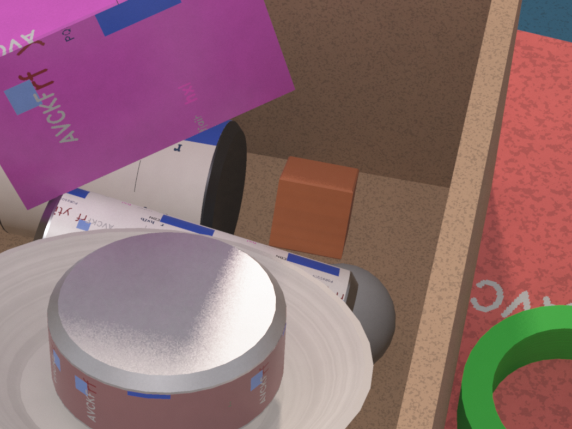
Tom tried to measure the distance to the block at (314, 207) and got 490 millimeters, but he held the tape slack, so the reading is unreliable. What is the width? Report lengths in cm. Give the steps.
Depth: about 60.3 cm
Opposite edges: (275, 200), (351, 214)
Size in pixels = sqrt((351 - 275)^2 + (214 - 200)^2) = 77 px
Focal length: about 1440 px
Actual size = depth * size in pixels / focal length = 60.3 * 77 / 1440 = 3.2 cm
